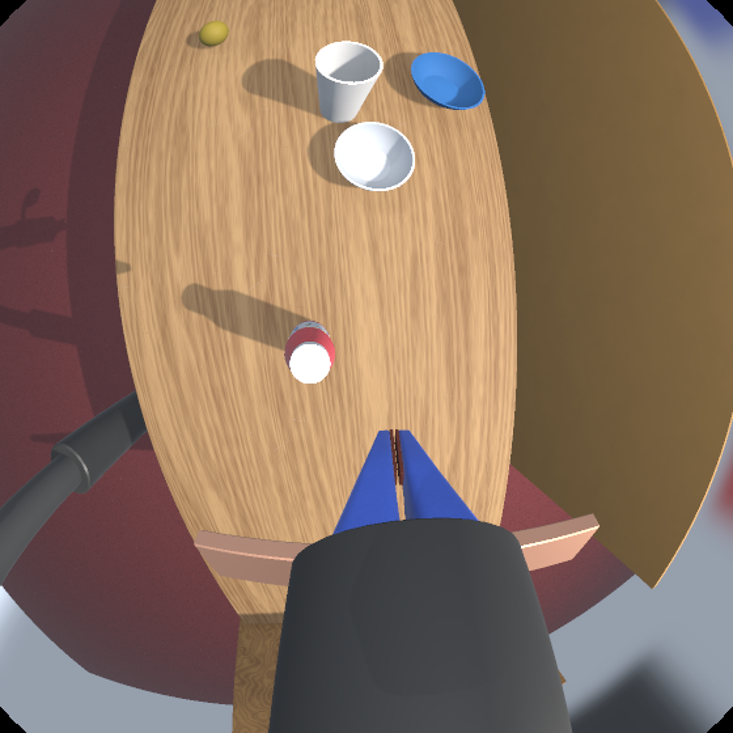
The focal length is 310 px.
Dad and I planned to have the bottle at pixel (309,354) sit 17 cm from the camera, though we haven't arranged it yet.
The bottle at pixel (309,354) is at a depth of 22.5 cm.
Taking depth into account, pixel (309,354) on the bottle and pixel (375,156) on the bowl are 26.5 cm apart.
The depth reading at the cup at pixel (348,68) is 23.7 cm.
